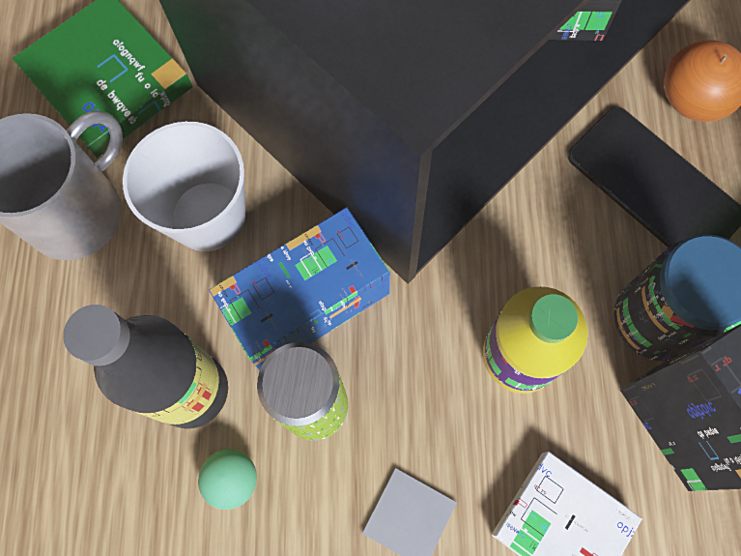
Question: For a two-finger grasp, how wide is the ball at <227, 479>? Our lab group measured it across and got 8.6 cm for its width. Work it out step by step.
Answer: Real size ≈ 8.6 cm (your figure)
No estimate is needed, so the answer is 8.6 cm.
